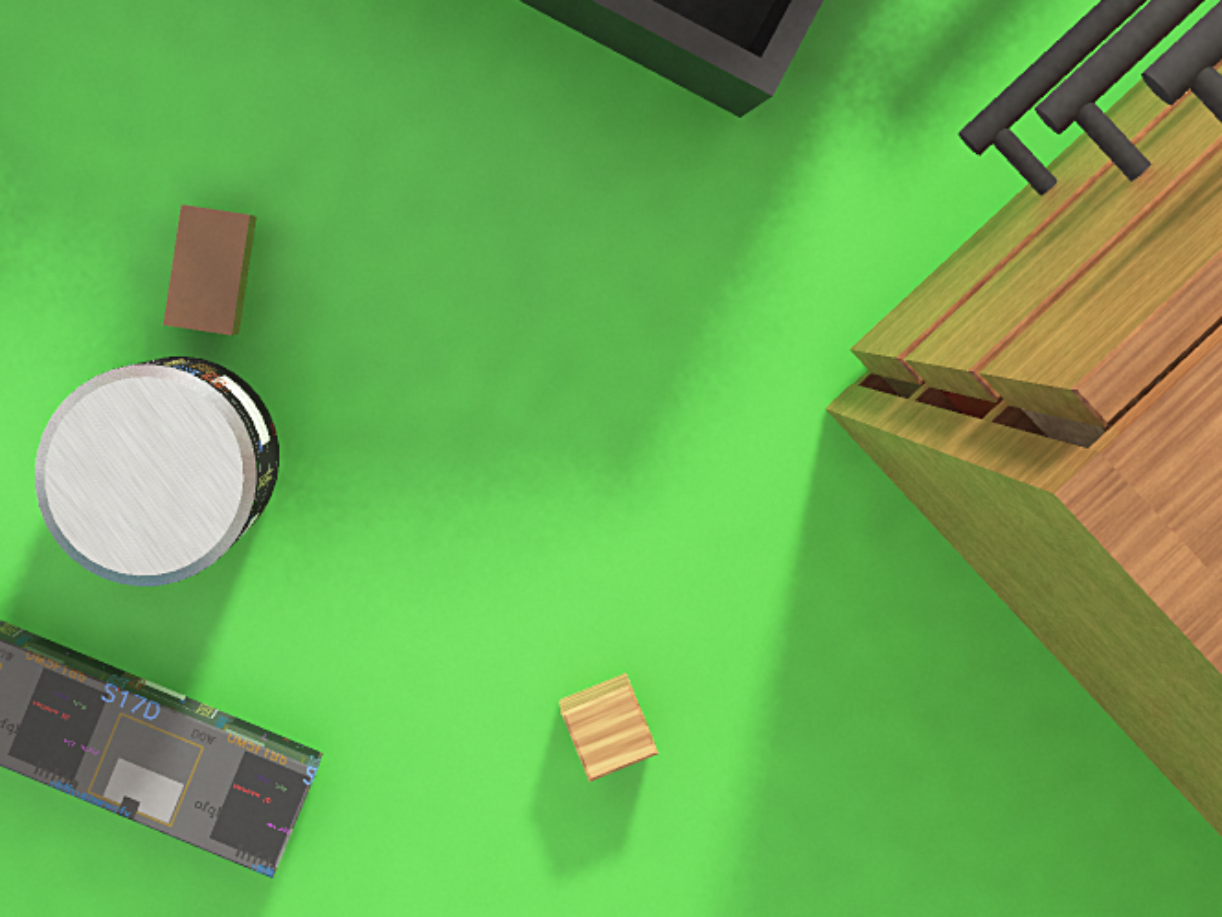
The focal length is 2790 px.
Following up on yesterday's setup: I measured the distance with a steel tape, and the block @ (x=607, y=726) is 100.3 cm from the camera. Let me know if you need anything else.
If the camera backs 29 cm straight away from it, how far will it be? It works out to 129.3 cm.
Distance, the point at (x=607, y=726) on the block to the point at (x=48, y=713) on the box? Straight line: 20 cm.
